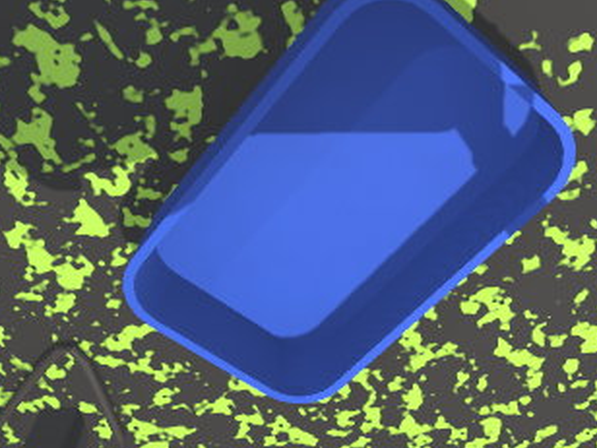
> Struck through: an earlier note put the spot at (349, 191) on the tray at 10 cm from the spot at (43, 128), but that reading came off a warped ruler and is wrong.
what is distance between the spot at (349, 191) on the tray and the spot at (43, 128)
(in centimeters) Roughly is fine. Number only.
9
